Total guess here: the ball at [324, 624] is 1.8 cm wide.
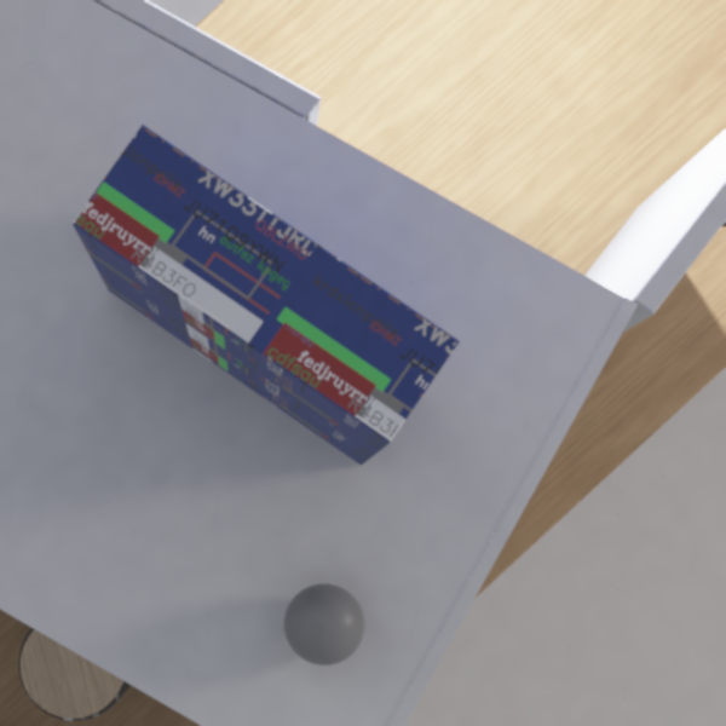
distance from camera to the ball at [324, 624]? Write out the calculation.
True size ≈ 4.1 cm
Edge pixels: (284, 624), (364, 624)
Apparent size = 364 - 284 = 80 px
Focal length ≈ 1950 px
Depth = focal length · true size / apparent size = 1950 · 4.1 / 80 = 99.9 cm
